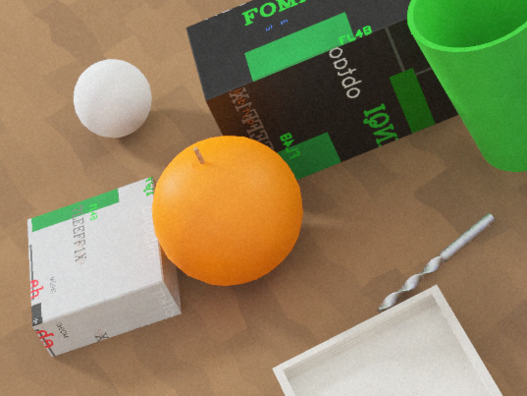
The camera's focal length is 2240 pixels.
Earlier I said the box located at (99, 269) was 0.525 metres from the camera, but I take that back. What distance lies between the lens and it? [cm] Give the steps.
Physical size ≈ 7.4 cm
Edges: (31, 290), (161, 246)
Size in the image = sqrt((161 - 31)^2 + (290 - 246)^2) = 137 px
Distance = focal length * physical size / size in the image = 2240 * 7.4 / 137 = 121.0 cm
